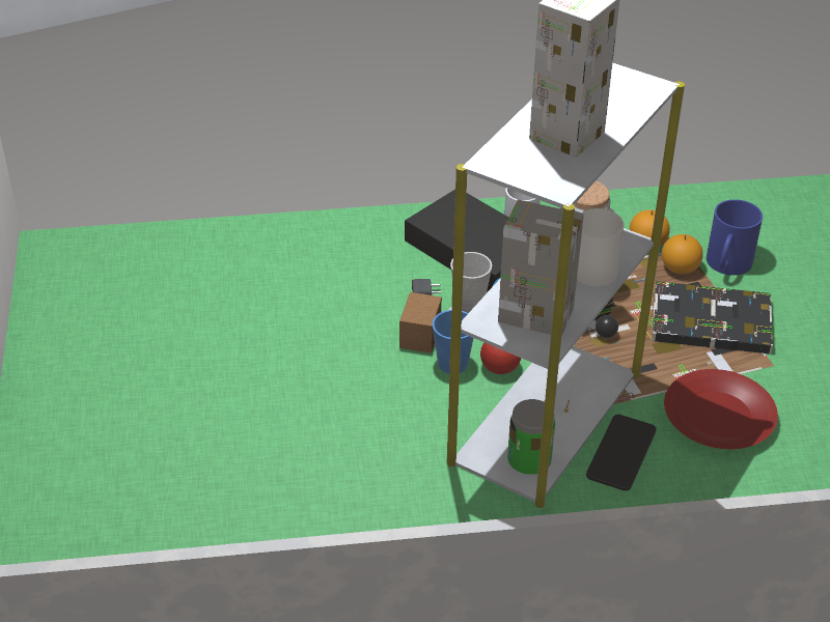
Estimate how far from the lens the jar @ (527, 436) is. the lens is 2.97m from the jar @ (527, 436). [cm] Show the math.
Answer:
Depth = 297.0 cm (given)
There's nothing to calculate: the depth is 297.0 cm.
